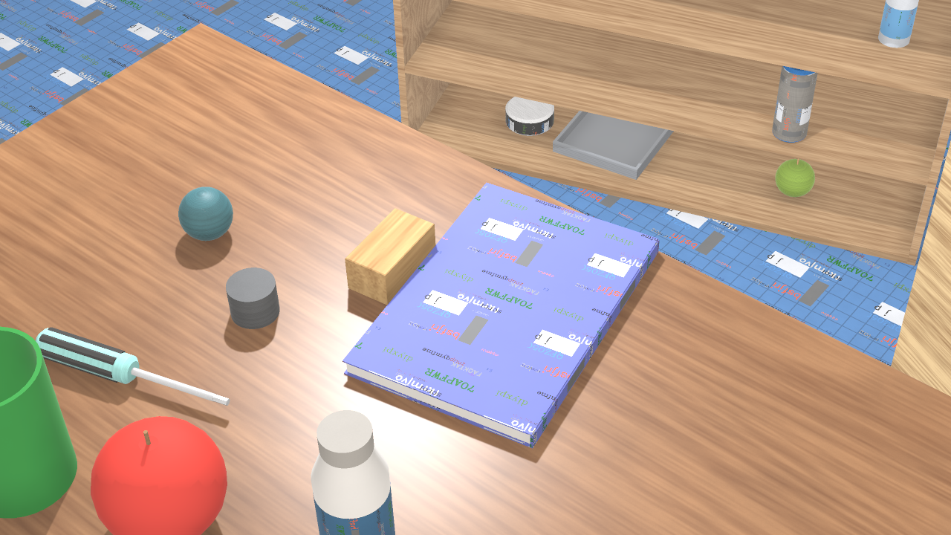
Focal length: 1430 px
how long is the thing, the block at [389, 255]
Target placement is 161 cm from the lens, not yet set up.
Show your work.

Depth ≈ 101.6 cm
Endpoints: (358, 291), (418, 217)
Size in the image = √((418 - 358)² + (291 - 217)²) = 95 px
Real size = depth · size in the image / focal length = 101.6 · 95 / 1430 = 6.7 cm
